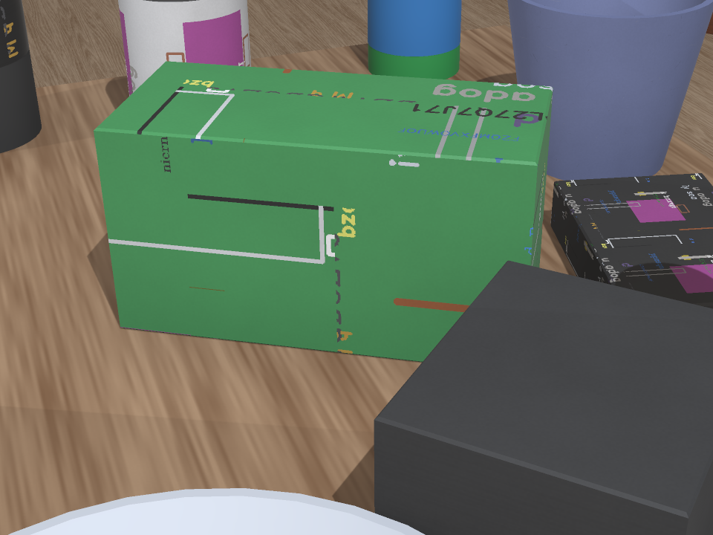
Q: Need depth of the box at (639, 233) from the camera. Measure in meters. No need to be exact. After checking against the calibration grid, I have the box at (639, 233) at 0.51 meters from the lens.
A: 0.51 meters from the camera.
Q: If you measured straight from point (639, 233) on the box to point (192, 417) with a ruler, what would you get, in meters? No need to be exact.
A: I get 0.21 meters.
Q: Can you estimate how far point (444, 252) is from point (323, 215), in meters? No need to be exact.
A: 0.05 meters
